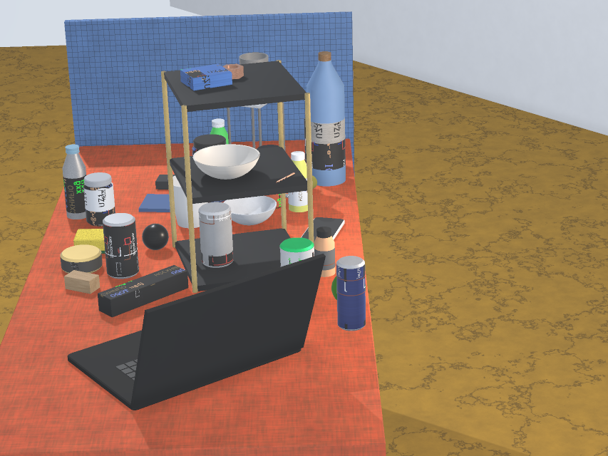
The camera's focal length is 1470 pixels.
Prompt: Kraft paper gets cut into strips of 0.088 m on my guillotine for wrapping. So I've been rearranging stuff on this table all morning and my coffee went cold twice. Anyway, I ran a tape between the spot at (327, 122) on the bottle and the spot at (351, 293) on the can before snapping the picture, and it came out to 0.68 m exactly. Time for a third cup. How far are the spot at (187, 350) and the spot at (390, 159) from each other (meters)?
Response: 3.08

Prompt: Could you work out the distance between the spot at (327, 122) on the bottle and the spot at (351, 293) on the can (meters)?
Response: 0.68

